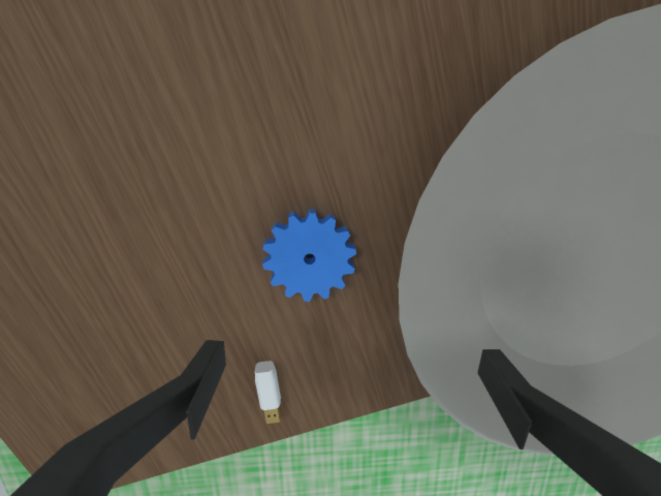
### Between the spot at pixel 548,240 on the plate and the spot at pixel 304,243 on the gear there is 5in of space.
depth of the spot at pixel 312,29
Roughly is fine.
roughly 6in

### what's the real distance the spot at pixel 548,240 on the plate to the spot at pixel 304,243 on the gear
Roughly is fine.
5in

